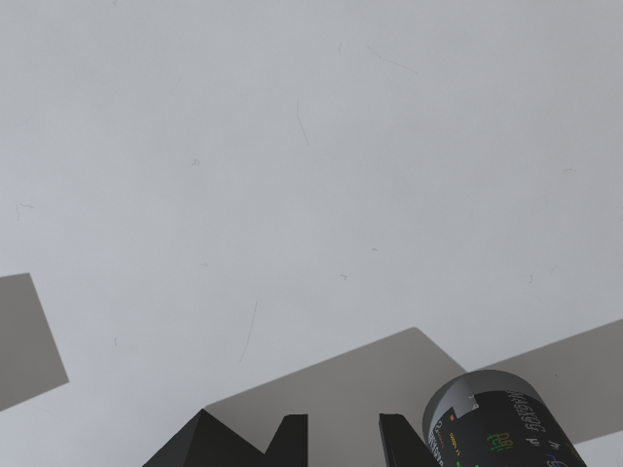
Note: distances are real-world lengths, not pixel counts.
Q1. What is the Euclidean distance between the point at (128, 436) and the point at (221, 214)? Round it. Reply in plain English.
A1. The direct distance between the point at (128, 436) and the point at (221, 214) works out to 12 cm.

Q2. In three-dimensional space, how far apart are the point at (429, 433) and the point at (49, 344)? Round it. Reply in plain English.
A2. The Euclidean distance from the point at (429, 433) to the point at (49, 344) measures 17 cm.

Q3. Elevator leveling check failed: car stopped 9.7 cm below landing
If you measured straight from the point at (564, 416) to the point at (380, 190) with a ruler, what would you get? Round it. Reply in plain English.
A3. The vector from the point at (564, 416) to the point at (380, 190) has a length of 14 cm.

